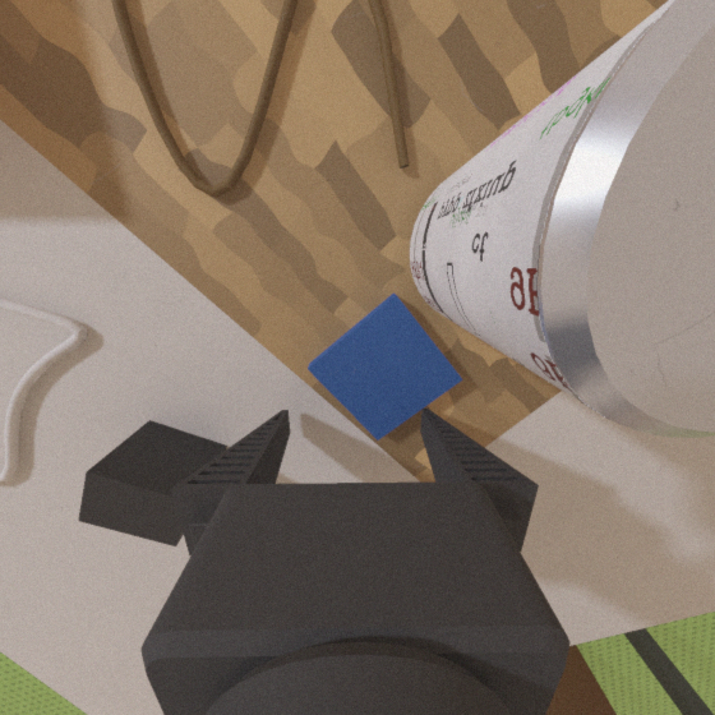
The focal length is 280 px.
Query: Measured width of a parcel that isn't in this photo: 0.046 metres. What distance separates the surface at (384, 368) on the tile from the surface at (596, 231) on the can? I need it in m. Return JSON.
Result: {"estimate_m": 0.118}
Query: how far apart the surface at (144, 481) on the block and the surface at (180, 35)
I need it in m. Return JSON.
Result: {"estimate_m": 0.193}
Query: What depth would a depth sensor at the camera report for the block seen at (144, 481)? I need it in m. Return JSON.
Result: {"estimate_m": 0.136}
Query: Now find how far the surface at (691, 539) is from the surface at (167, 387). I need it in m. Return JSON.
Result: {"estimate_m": 0.391}
